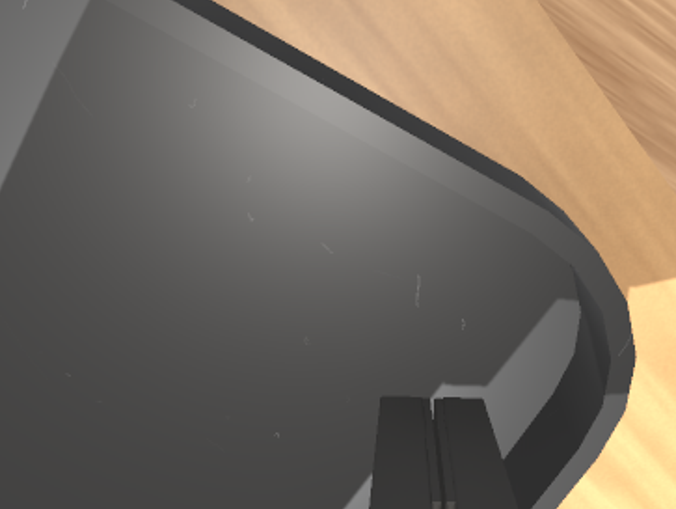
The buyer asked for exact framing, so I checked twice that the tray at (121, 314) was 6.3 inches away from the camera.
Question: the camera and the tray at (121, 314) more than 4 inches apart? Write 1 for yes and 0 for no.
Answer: 1

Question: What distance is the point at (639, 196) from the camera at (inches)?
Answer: about 5.7 inches

